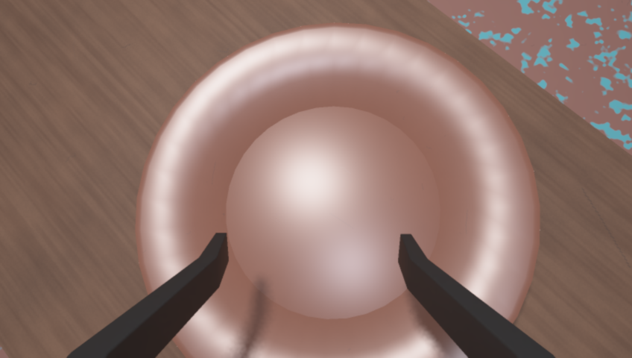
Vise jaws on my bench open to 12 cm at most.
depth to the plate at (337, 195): 21.5 cm.
